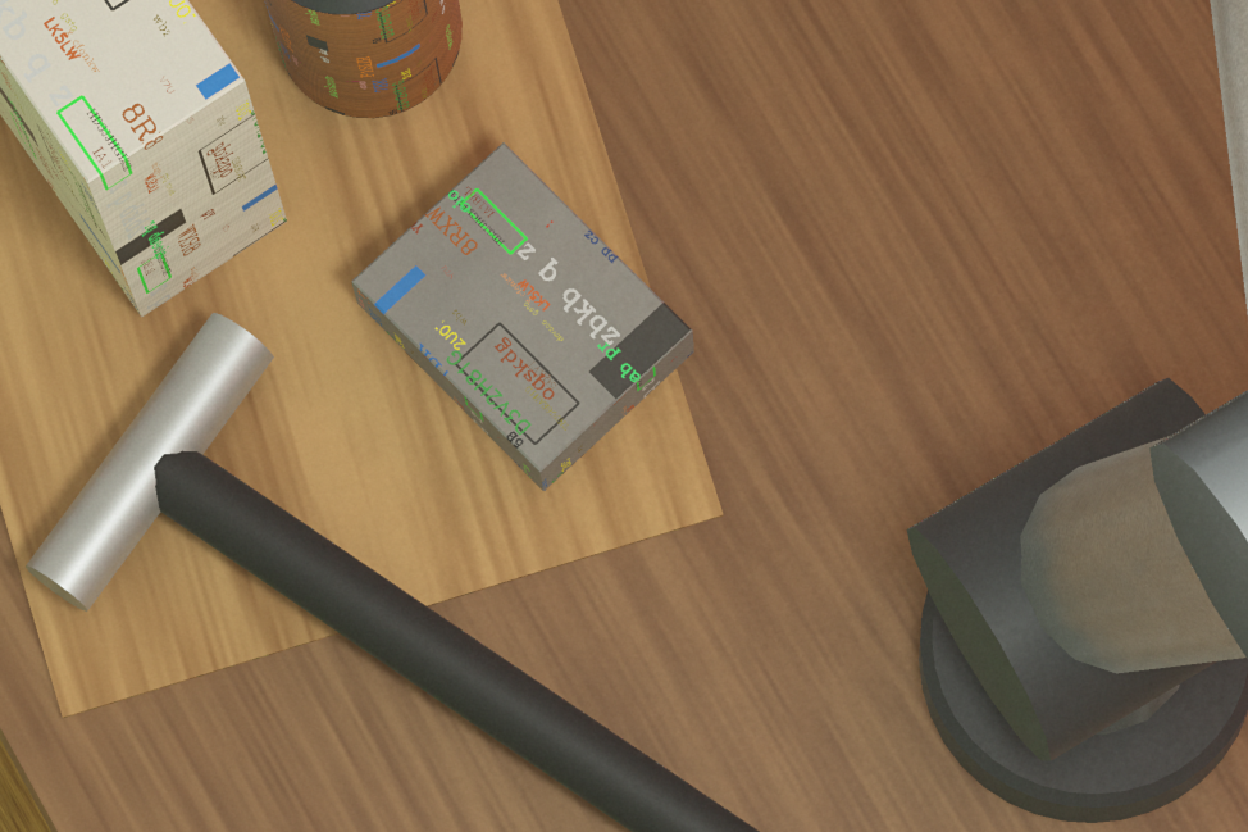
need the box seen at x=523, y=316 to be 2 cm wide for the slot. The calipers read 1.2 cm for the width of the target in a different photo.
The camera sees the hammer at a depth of 206 cm.
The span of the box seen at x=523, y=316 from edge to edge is 10 cm.
